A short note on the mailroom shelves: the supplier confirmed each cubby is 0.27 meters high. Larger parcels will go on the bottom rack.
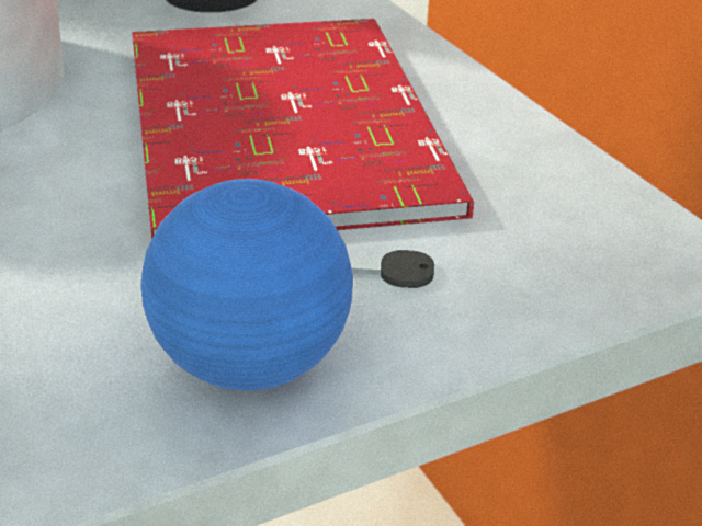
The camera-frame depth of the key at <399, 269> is 0.461 meters.
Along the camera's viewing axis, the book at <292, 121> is 0.552 meters out.
